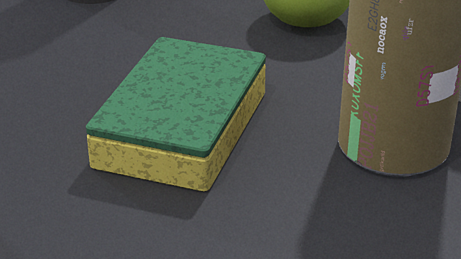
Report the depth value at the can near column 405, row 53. approx. 19.1 in
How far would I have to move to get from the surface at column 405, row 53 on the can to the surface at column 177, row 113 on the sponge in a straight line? approx. 5.3 in
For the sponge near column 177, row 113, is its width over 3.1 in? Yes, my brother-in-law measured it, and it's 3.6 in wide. yes
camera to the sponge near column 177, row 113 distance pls approx. 22.8 in
